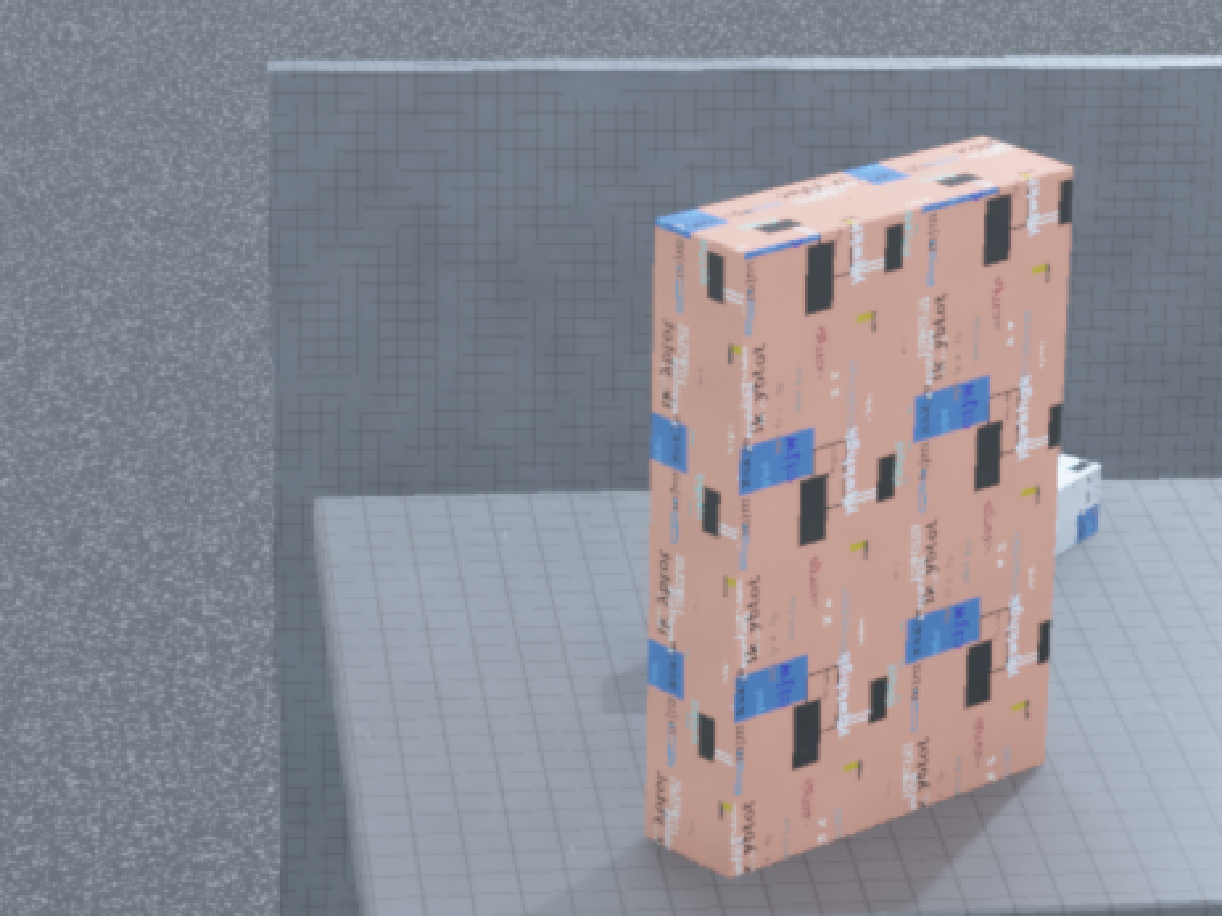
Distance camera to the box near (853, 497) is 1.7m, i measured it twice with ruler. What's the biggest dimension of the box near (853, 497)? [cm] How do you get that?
Distance from the camera: about 170.0 cm (as stated)
Opposite edges: (845, 836), (865, 168)
Apparent span = sqrt((865 - 845)^2 + (836 - 168)^2) = 668 px
Focal length: about 5180 px
Actual span = distance from the camera * apparent span / focal length = 170.0 * 668 / 5180 = 21.9 cm
